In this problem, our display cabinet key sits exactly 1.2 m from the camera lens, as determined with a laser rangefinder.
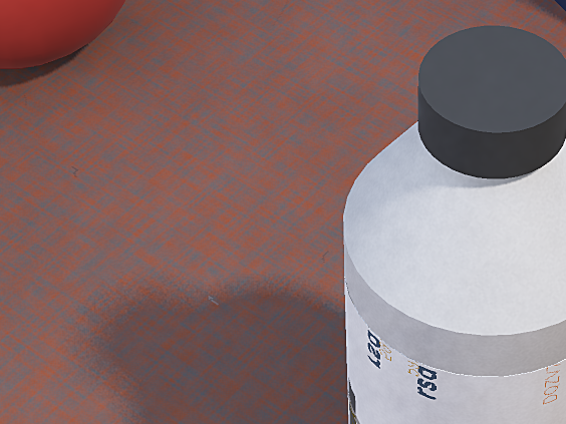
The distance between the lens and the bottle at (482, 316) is 0.38 m.
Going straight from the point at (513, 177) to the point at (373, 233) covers 0.03 m.
